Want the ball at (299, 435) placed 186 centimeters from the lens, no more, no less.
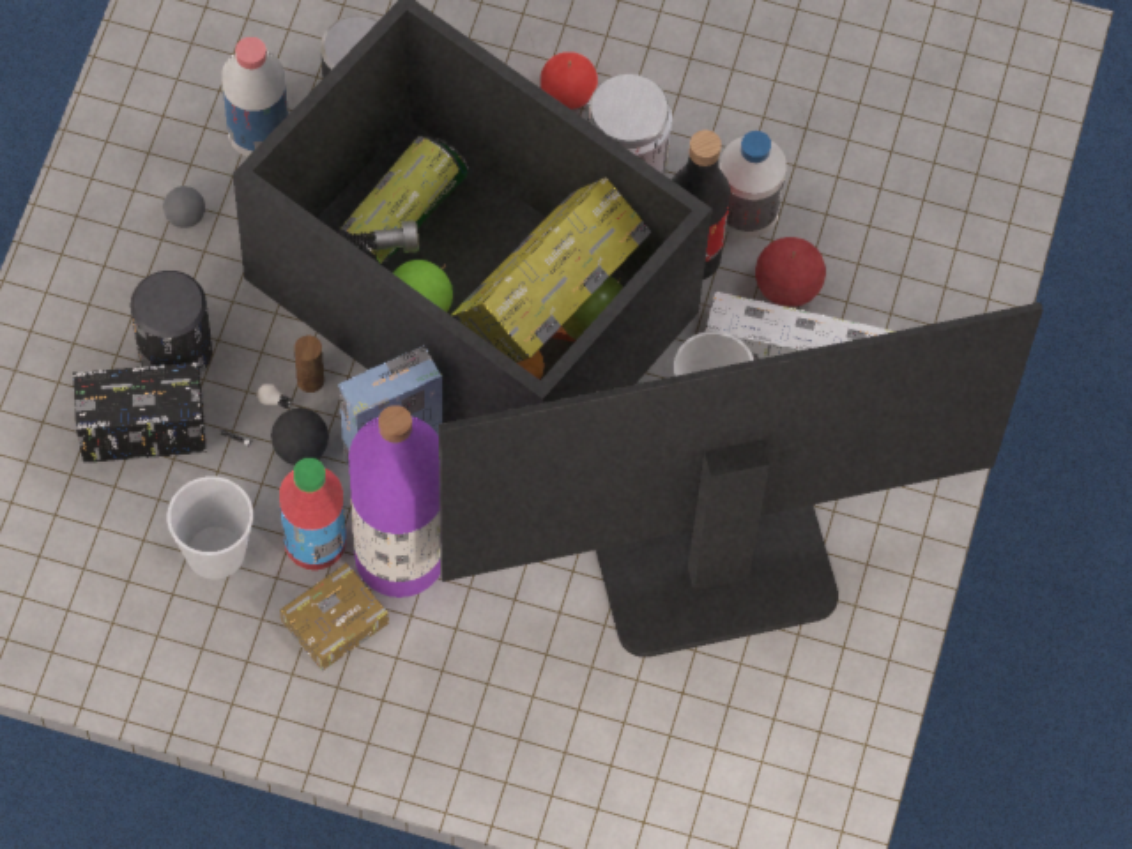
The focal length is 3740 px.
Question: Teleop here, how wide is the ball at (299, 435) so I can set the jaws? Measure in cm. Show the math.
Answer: Depth ≈ 365.6 cm
Endpoints: (271, 441), (326, 429)
Span in the image = √((326 - 271)² + (441 - 429)²) = 56 px
Physical span = depth · span in the image / focal length = 365.6 · 56 / 3740 = 5.5 cm
